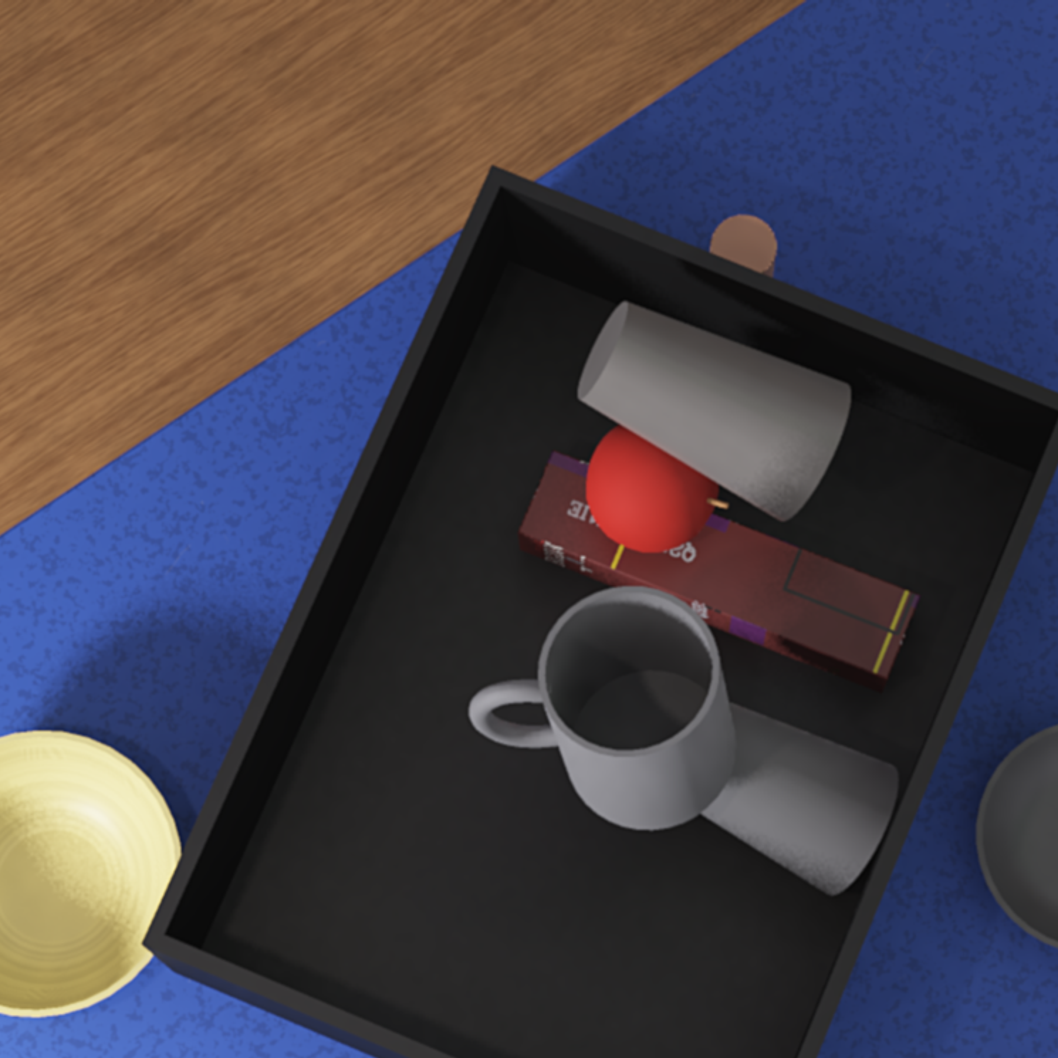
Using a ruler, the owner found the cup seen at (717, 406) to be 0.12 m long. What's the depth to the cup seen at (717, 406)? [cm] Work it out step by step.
Real size = 12.0 cm (from the question)
Edge pixels: (595, 343), (830, 460)
Size in pixels = sqrt((830 - 595)^2 + (460 - 343)^2) = 263 px
Focal length ≈ 3530 px
Distance from the camera = focal length * real size / size in pixels = 3530 * 12.0 / 263 = 161.1 cm
